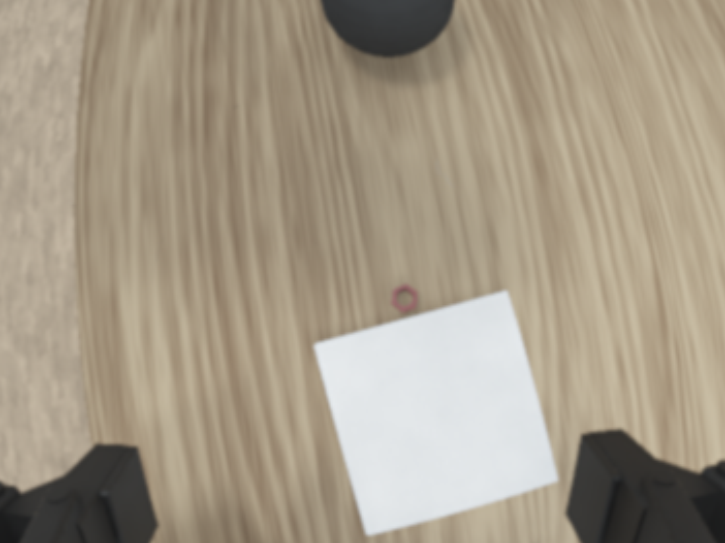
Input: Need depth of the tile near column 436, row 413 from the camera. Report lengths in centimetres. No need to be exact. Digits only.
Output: 20
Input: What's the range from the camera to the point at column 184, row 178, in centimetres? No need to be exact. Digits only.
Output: 23
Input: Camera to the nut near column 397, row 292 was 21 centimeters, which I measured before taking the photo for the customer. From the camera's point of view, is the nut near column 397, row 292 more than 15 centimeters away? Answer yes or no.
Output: yes
